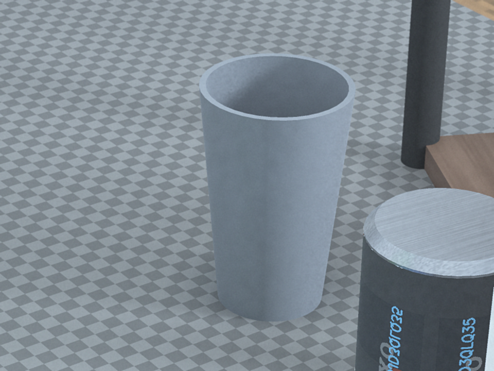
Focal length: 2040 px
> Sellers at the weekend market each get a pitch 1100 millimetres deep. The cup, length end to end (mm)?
124 millimetres.
